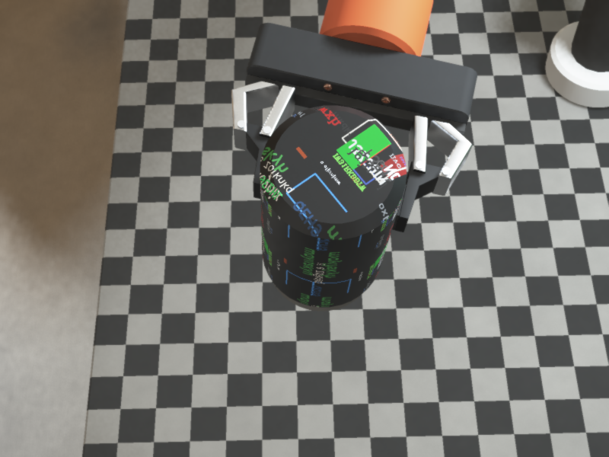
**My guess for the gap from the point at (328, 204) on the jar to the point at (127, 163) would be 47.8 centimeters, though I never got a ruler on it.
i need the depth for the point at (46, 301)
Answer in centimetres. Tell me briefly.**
Approximately 186.5 cm.

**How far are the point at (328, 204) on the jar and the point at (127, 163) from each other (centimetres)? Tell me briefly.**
About 54.9 cm, straight-line.

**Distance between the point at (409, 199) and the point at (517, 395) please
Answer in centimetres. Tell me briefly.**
Estimated: 37.2 cm.

